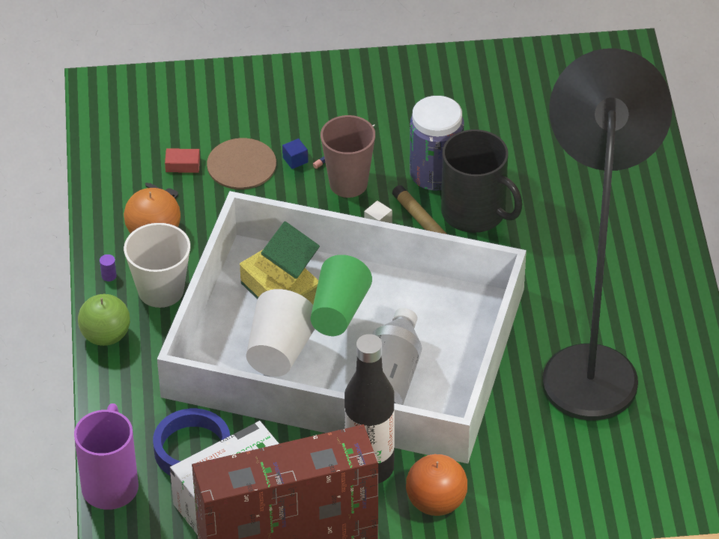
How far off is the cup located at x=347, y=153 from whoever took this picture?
It's roughly 3.56 metres from the lens.

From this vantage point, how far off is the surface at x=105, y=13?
4.92 metres or so.

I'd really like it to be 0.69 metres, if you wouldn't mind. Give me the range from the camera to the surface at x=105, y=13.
I'd estimate 4.92 metres.

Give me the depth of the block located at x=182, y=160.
3.66 metres from the camera.

